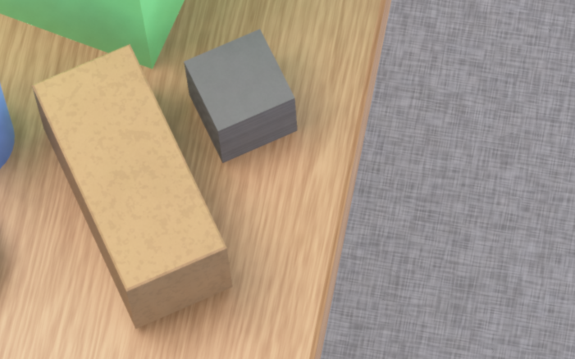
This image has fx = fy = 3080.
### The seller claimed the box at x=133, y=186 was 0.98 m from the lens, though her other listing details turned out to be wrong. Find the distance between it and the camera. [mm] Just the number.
1191

